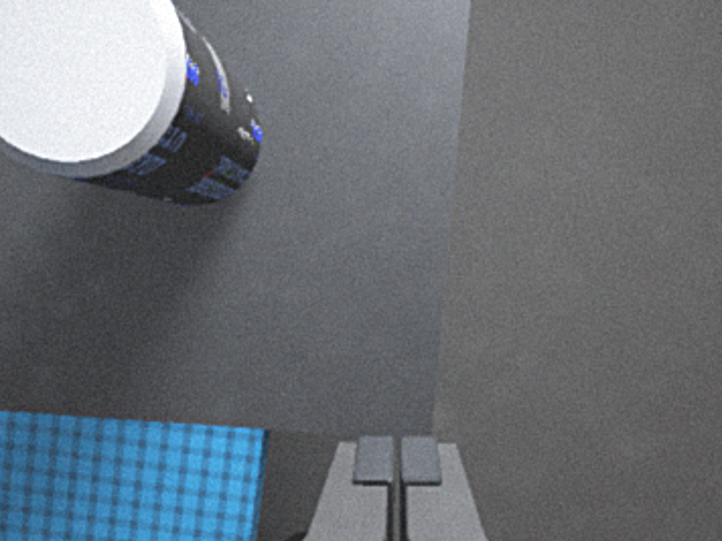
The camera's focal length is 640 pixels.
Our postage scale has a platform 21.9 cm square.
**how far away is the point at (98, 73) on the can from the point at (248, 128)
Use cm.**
They're about 9.2 cm apart.

